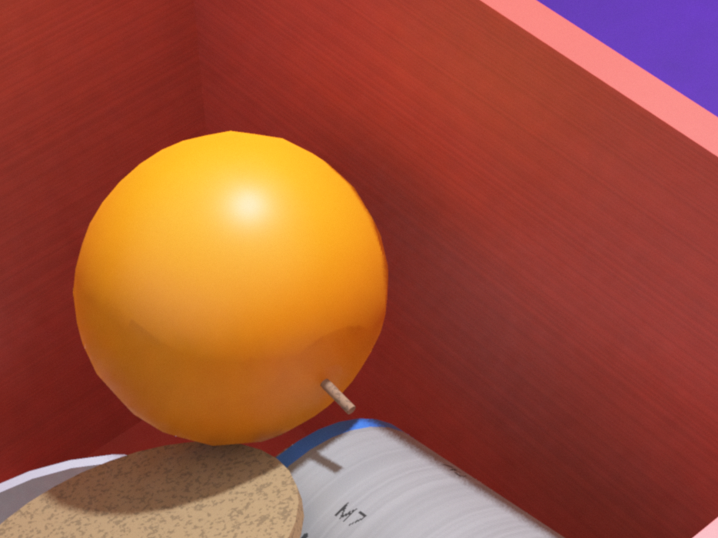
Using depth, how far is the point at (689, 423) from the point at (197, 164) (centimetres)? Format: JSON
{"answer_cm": 13}

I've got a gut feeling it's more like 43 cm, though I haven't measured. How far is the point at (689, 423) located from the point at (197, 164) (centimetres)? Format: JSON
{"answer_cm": 13}

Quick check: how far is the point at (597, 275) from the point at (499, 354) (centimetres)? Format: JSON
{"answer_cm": 6.1}

